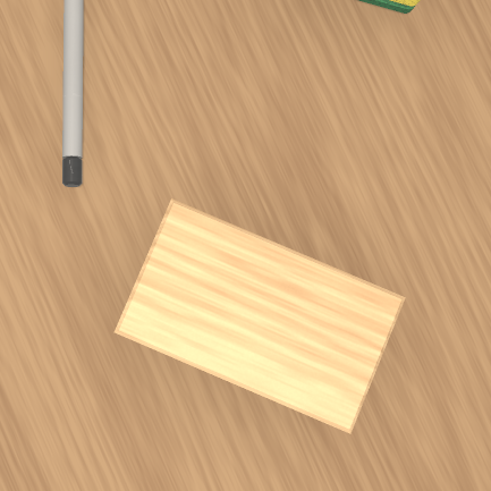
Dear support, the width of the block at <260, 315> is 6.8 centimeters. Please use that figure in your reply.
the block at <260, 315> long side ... 11.8 centimeters
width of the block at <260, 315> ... 6.8 centimeters
